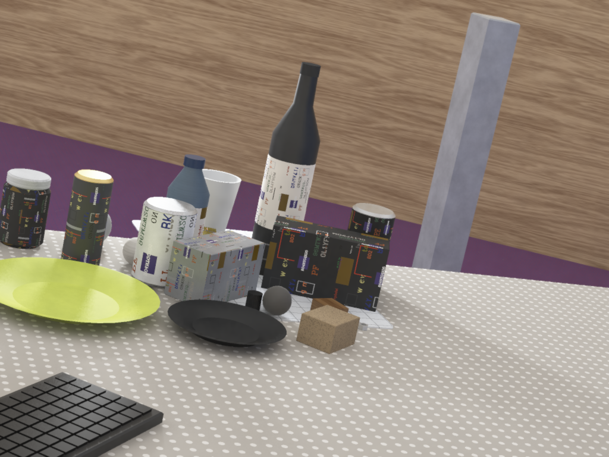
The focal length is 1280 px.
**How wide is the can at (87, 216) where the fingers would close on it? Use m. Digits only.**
0.05

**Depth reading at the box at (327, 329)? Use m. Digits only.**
1.62

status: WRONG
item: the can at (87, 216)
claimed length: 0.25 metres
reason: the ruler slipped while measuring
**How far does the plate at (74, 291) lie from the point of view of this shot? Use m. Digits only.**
1.65

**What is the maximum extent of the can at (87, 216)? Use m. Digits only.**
0.12

